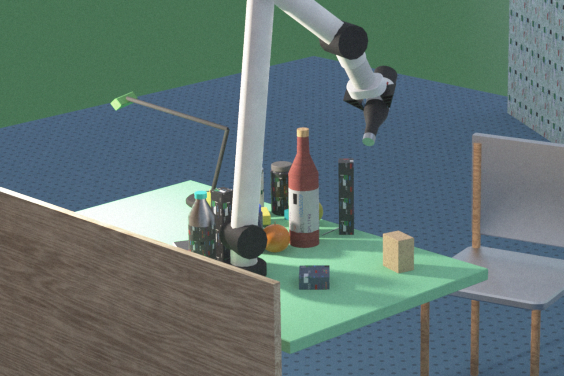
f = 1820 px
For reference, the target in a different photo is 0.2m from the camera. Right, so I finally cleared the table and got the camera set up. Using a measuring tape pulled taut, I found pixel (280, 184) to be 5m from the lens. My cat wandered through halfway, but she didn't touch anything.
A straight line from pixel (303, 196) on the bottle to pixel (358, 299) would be 0.4m long.
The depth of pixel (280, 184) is 5m.
